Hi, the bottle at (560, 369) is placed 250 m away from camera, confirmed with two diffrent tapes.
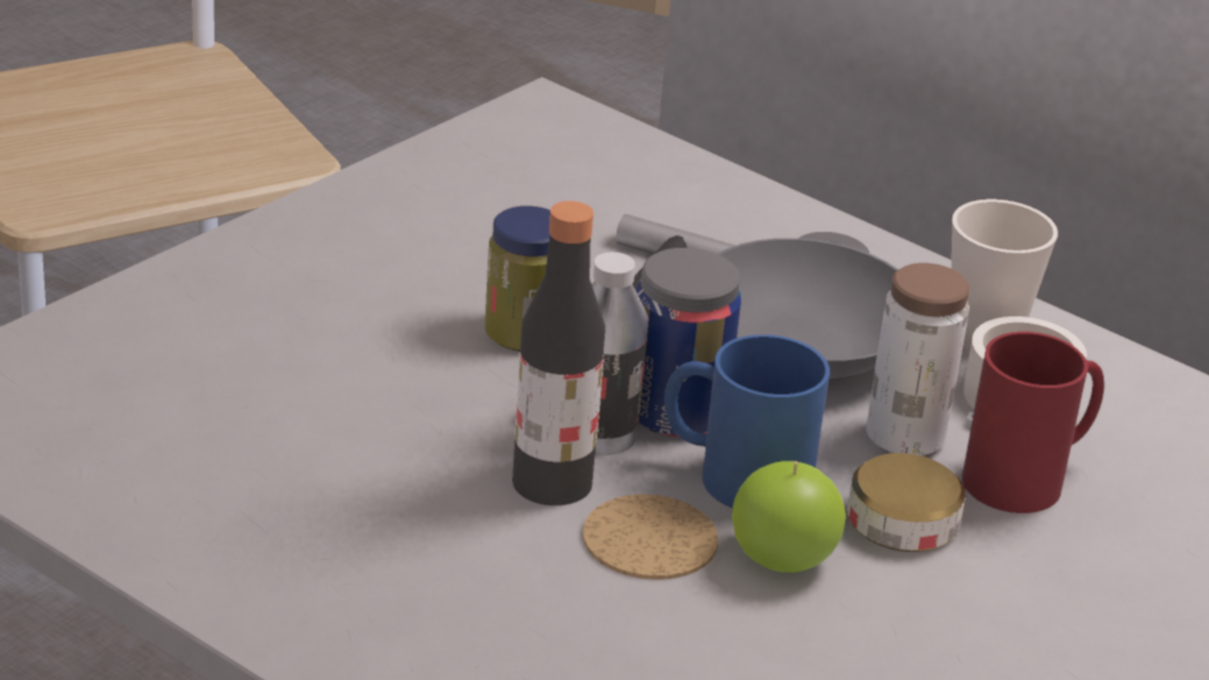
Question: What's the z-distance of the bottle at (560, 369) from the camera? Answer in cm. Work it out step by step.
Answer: 250 m can't be right, so I'll go by the picture.
True size ≈ 5.9 cm
Edge pixels: (521, 350), (603, 356)
Apparent size = √((603 − 521)² + (356 − 350)²) = 82 px
Focal length ≈ 2520 px
Depth = focal length × true size ÷ apparent size = 2520 × 5.9 ÷ 82 = 181.3 cm
